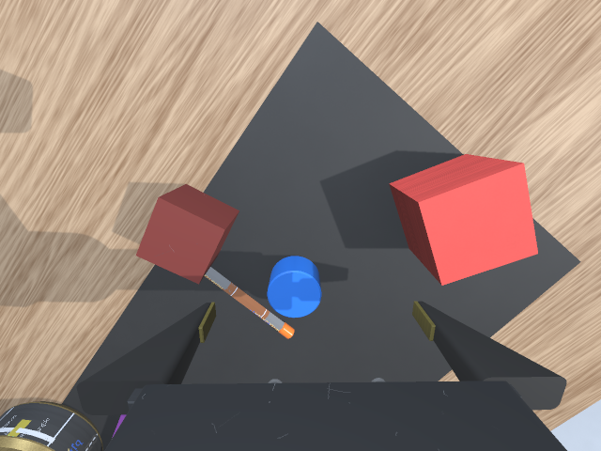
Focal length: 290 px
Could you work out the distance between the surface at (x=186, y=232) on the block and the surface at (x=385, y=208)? 11.6 centimetres
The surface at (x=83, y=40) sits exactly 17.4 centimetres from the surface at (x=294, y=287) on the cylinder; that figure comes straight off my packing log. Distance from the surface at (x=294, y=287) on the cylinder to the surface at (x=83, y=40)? 17.4 centimetres
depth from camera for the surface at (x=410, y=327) 20.6 centimetres
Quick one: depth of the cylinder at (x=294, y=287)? 17.1 centimetres
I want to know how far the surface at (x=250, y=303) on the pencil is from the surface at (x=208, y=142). 10.5 centimetres
